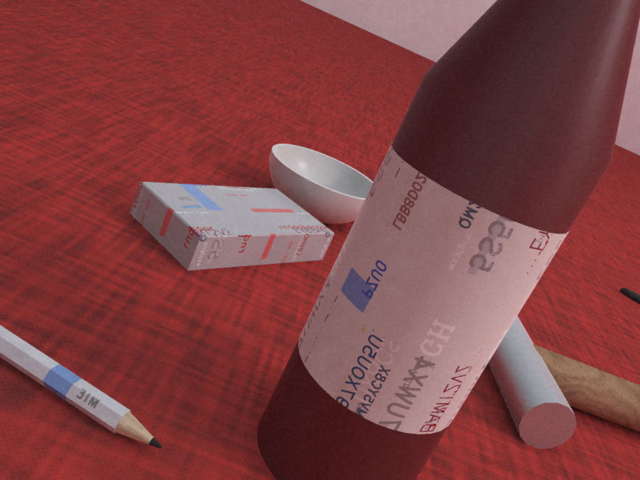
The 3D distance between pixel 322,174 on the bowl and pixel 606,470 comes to 28.8 cm.
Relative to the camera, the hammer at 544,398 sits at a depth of 29.8 cm.
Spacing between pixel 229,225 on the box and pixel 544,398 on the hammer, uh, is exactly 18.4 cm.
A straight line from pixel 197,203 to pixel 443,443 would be 18.2 cm long.
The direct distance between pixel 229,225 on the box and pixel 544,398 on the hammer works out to 18.4 cm.
